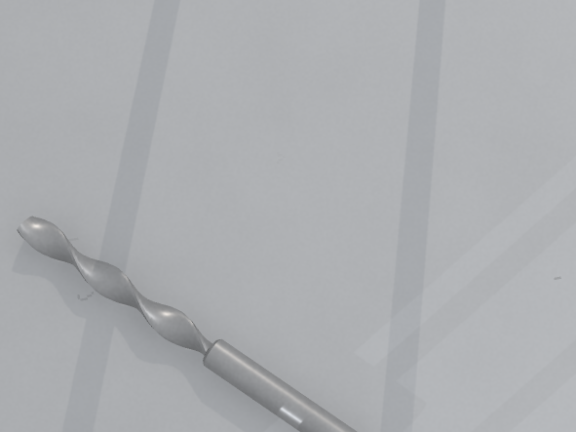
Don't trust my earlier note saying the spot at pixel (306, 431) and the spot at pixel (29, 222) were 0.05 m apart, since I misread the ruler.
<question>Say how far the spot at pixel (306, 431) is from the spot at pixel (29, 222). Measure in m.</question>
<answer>Close to 0.07 m.</answer>
